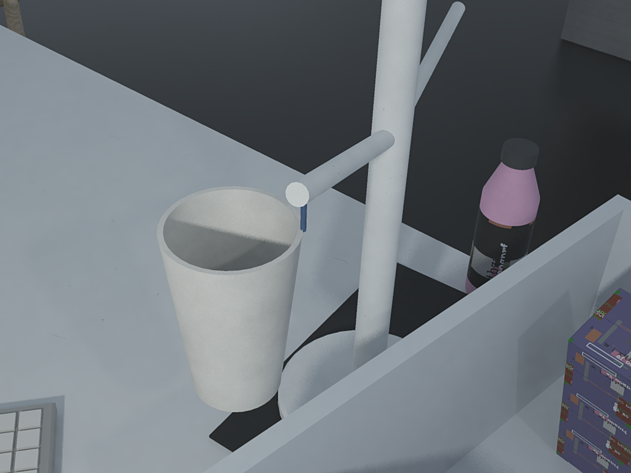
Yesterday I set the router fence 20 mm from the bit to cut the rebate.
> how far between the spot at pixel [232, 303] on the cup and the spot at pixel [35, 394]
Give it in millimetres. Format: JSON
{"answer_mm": 347}
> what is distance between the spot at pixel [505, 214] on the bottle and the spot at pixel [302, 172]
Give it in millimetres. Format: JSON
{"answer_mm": 1516}
